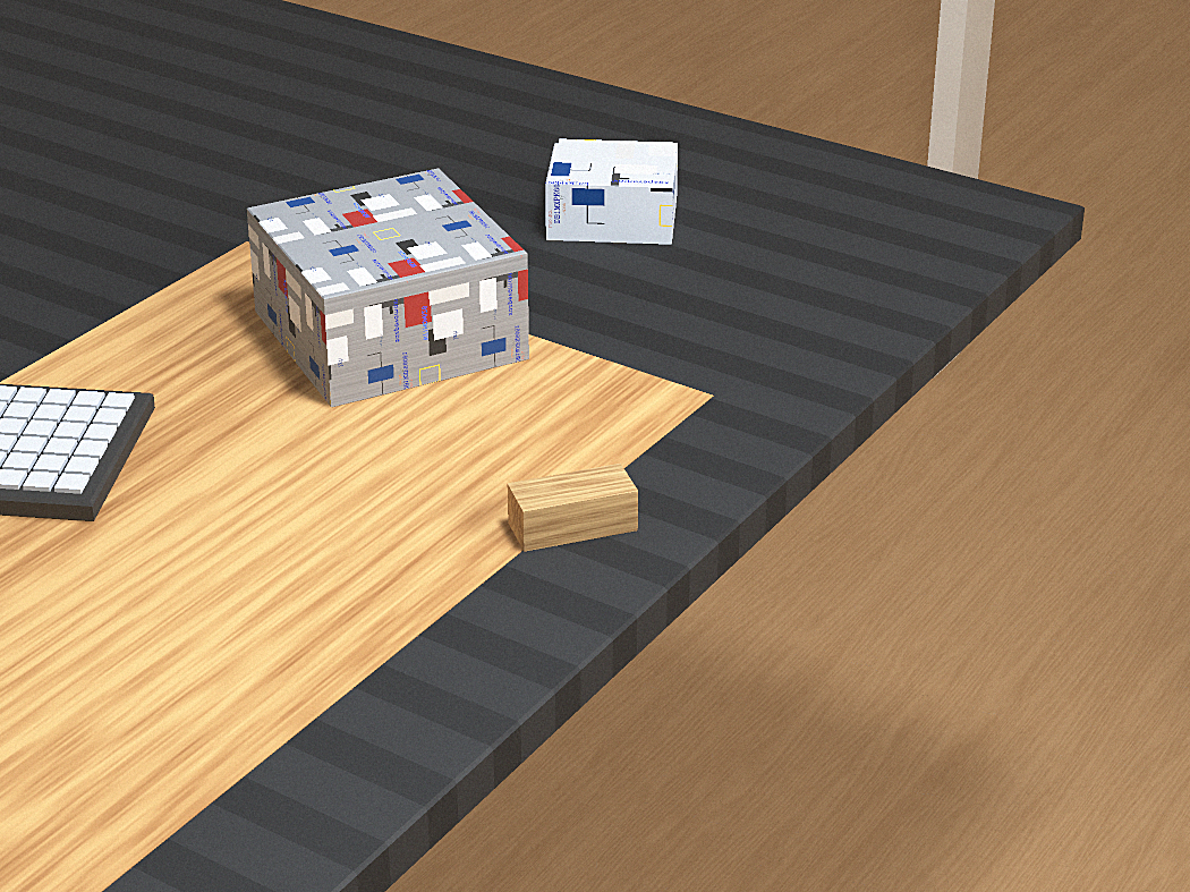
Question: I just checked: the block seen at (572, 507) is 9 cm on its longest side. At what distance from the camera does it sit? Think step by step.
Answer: True span = 9.0 cm (from the question)
Endpoints: (507, 518), (637, 495)
Span in the image = √((637 - 507)² + (518 - 495)²) = 132 px
Focal length ≈ 2360 px
Distance = focal length · true span / span in the image = 2360 · 9.0 / 132 = 160.9 cm
